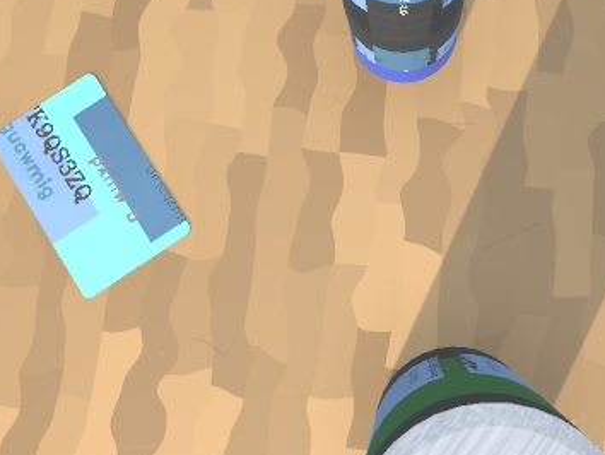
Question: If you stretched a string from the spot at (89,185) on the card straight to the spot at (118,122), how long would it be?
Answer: 0.031 meters.

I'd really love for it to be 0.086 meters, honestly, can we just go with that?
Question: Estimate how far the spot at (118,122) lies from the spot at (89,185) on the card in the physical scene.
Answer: 0.031 meters.

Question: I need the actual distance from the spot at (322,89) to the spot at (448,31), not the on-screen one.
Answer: 0.066 meters.

